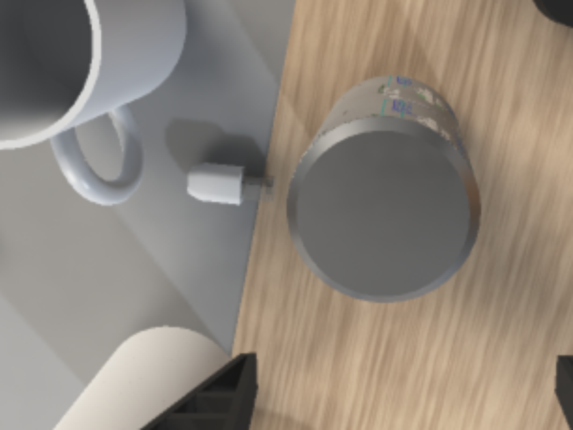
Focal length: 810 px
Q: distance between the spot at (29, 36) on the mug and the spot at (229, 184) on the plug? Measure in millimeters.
119 millimeters
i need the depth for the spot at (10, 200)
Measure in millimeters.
424 millimeters
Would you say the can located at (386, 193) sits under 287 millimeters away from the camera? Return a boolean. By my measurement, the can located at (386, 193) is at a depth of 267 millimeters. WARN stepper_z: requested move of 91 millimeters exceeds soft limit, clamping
True
